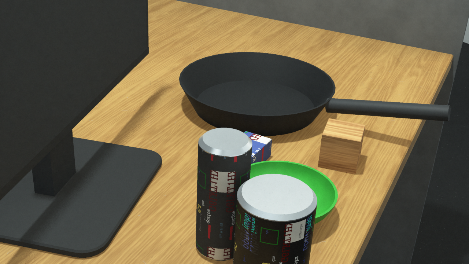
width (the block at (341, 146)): 0.052 meters
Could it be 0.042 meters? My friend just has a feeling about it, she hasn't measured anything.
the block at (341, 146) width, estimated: 0.052 meters
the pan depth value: 1.014 meters
